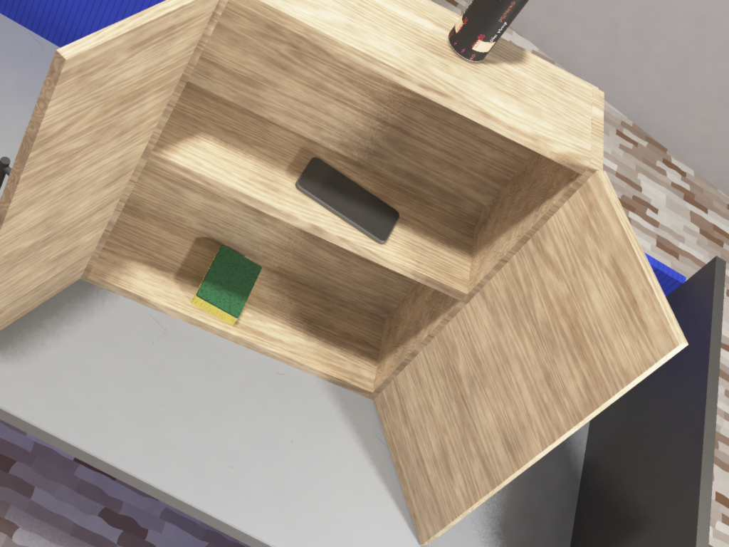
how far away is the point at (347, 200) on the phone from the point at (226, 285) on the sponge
The 3D distance between the point at (226, 285) on the sponge and the point at (347, 200) on the phone comes to 0.29 m.

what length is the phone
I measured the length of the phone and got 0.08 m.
The overall length of the phone works out to 0.08 m.

